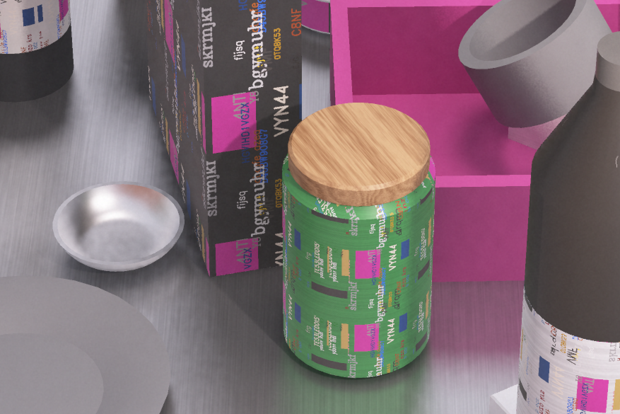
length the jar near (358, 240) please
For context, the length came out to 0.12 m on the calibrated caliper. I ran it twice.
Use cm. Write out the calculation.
True size = 12.0 cm, as given
No estimate is needed, so the answer is 12.0 cm.
